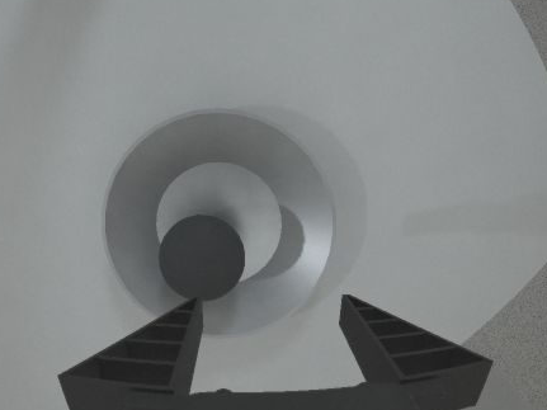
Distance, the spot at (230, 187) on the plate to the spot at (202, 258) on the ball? 0.067 meters
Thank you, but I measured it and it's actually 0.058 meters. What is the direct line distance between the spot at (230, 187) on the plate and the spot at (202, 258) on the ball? 0.058 meters
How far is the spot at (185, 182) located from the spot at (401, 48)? 0.172 meters
